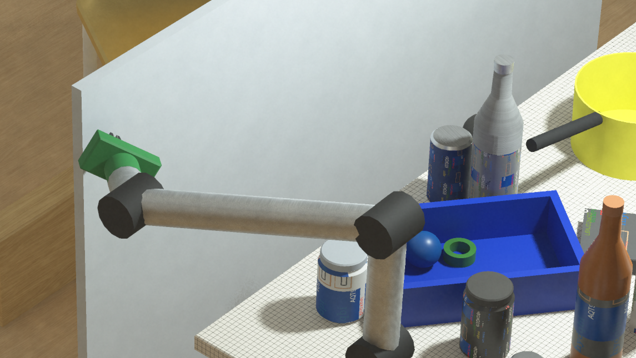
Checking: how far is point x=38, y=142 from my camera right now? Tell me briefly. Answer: 6.17m.
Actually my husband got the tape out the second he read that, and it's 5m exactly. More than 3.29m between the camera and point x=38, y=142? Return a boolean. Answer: true
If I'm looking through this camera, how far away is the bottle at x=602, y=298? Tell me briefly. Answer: The depth is 3.41m.
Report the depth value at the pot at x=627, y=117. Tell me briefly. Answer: 3.91m.
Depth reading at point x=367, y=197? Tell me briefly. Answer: That's 4.08m.
